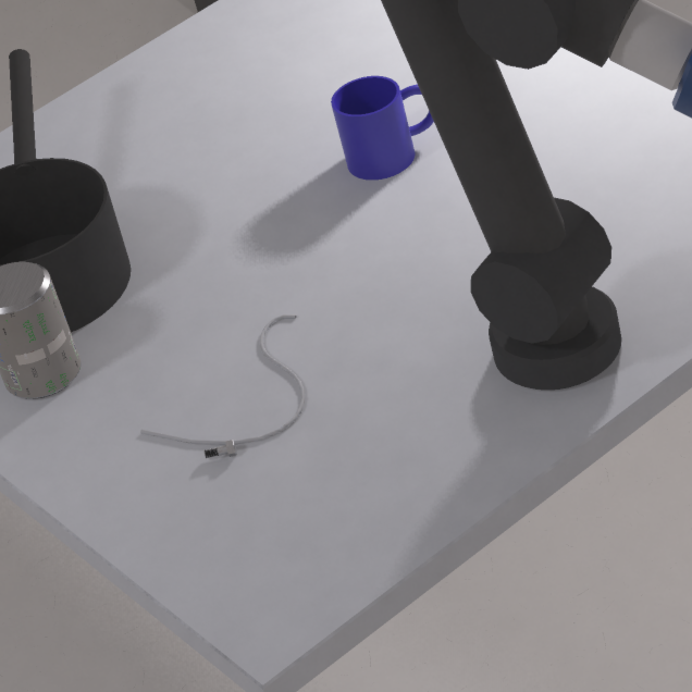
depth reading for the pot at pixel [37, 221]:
2.44 metres
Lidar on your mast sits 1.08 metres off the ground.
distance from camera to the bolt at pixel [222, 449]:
2.14 metres
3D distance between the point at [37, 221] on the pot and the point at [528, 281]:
0.61 metres
